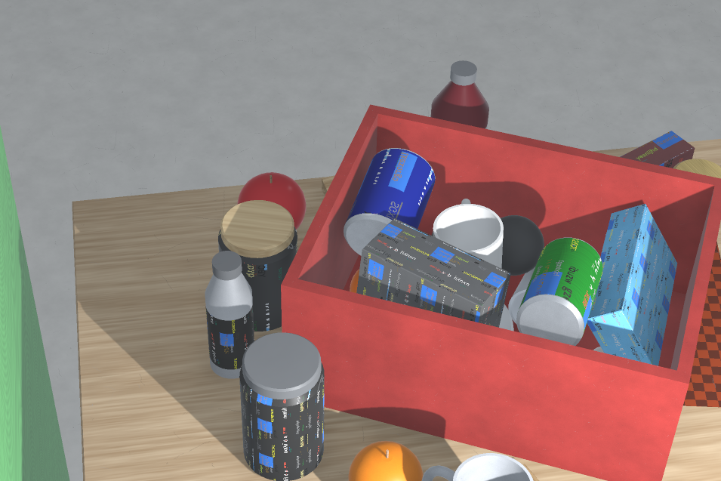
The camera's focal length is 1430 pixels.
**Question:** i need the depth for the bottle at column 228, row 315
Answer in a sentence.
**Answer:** Measured from the camera, the bottle at column 228, row 315 is 4.8 ft away.

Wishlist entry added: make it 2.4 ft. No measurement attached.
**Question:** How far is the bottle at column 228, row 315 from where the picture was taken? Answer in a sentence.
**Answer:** The scene depth at the bottle at column 228, row 315 is 4.8 ft.

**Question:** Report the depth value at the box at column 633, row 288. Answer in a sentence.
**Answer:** Along the camera's viewing axis, the box at column 633, row 288 is 4.8 ft out.

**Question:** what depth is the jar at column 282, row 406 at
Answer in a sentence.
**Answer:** Seen from the camera, the jar at column 282, row 406 lies at a depth of 4.4 ft.

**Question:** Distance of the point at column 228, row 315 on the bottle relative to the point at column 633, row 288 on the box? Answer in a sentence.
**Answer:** The straight-line distance between the point at column 633, row 288 on the box and the point at column 228, row 315 on the bottle is 1.4 ft.

